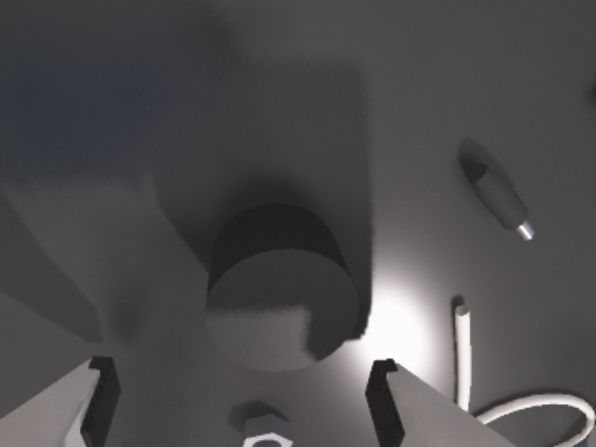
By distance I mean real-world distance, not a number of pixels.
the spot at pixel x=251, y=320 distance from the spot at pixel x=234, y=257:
1.7cm
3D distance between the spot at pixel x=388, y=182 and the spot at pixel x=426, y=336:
6.6cm
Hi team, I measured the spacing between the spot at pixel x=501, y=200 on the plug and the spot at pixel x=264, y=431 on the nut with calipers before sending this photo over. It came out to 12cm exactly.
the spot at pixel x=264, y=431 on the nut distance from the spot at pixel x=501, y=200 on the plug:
12cm
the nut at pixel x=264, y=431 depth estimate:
15.1cm
